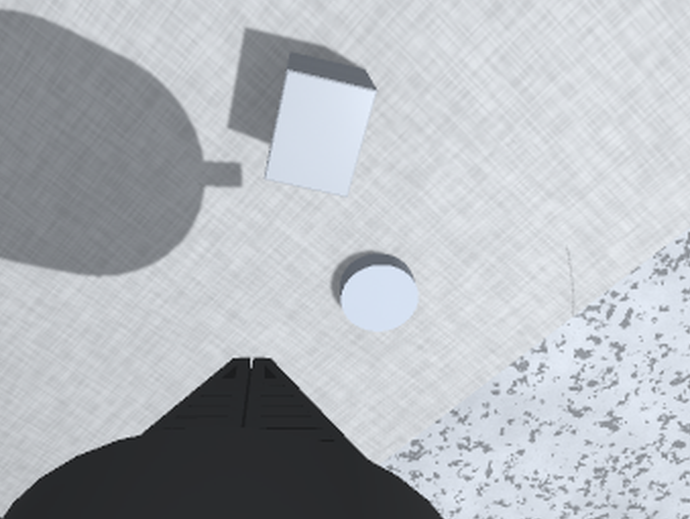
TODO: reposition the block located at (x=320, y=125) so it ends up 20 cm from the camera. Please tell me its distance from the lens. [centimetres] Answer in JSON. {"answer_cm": 18.3}
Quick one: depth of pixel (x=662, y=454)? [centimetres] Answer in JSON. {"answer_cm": 31.8}
